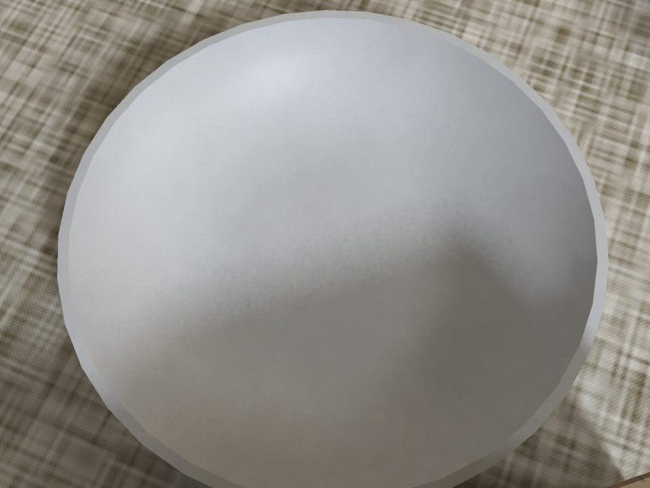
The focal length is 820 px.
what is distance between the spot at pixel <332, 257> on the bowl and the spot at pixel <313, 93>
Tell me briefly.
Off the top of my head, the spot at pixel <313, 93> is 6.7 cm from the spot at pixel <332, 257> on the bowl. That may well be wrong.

Looks like 5.5 cm.

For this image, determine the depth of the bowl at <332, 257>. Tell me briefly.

About 24.8 cm from the camera.

